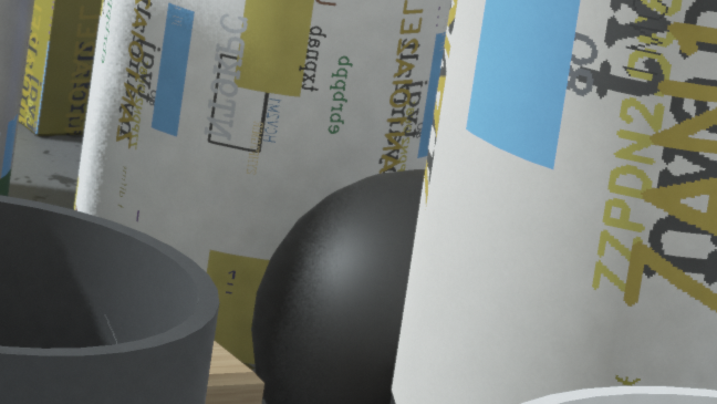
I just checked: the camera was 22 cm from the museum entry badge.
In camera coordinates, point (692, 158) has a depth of 106 cm.
